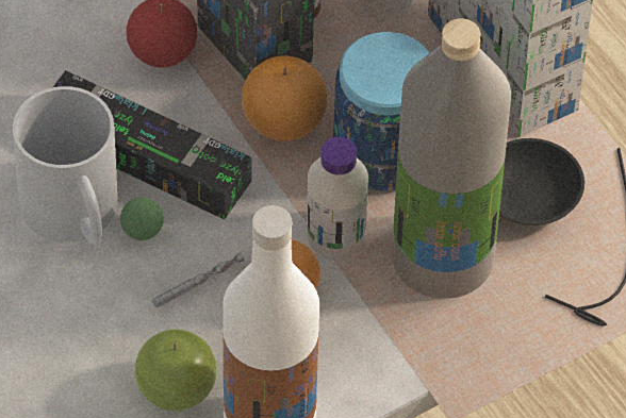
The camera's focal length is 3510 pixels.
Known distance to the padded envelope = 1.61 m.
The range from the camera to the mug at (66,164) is 3.06 m.
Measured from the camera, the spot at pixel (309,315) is 2.74 m away.
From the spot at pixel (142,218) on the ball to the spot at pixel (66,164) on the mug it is 0.11 m.
